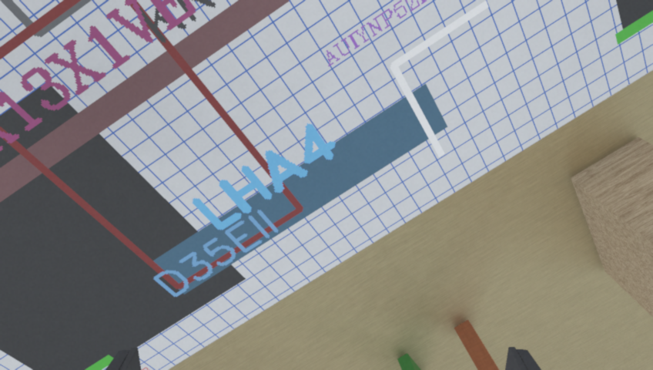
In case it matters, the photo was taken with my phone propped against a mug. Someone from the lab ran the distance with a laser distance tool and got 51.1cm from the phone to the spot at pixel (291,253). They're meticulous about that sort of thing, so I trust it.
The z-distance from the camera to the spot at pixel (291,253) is 51.1cm.
